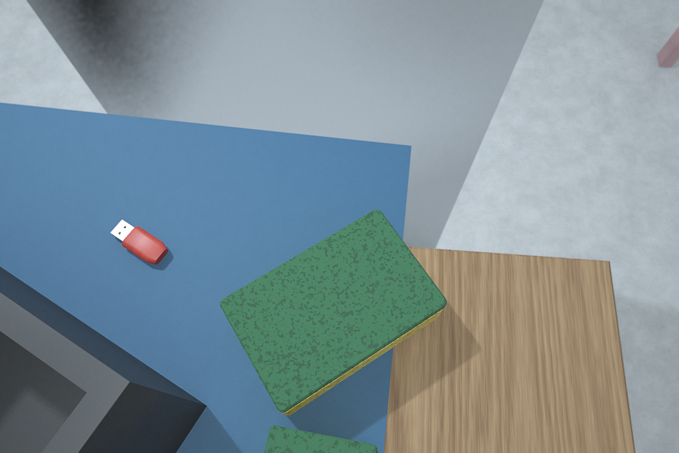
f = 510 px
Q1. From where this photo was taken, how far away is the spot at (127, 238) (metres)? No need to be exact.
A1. about 0.35 meters

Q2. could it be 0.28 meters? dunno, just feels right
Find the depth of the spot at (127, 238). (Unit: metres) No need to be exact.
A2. about 0.35 meters

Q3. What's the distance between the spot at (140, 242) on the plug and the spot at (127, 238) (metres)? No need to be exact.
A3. about 0.01 meters

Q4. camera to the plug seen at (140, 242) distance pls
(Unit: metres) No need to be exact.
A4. about 0.34 meters

